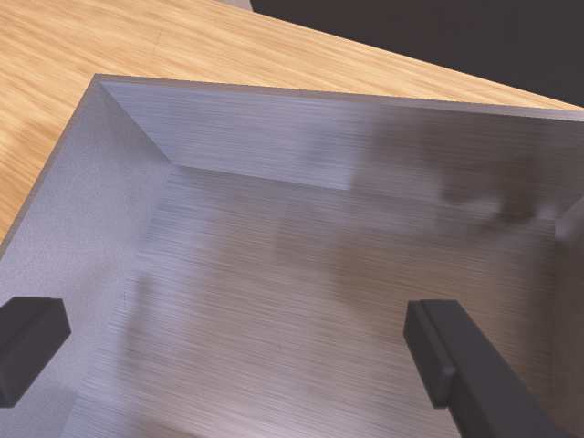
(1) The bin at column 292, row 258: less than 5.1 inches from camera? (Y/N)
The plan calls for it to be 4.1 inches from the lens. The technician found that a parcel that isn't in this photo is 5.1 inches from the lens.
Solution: N
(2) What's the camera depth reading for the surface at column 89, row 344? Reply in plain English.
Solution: About 8.6 inches from the camera.
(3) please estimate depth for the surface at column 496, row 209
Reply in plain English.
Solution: About 8.3 inches from the camera.
